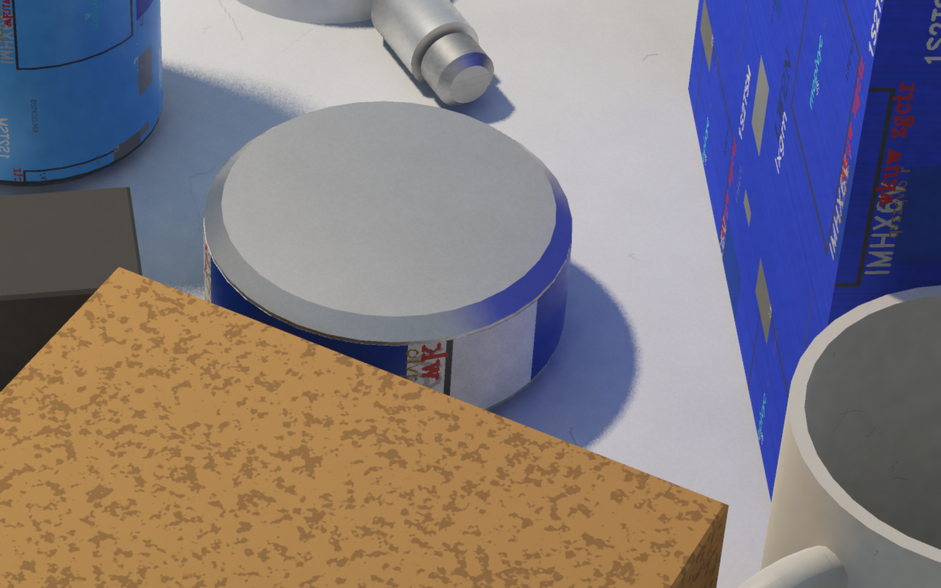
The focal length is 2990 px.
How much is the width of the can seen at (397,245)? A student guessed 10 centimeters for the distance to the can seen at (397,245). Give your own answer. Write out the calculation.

Depth ~ 69.1 cm
Endpoints: (225, 164), (566, 298)
Span in the image = sqrt((566 - 225)**2 + (298 - 164)**2) = 366 px
Physical span = depth * span in the image / focal length = 69.1 * 366 / 2990 = 8.5 cm
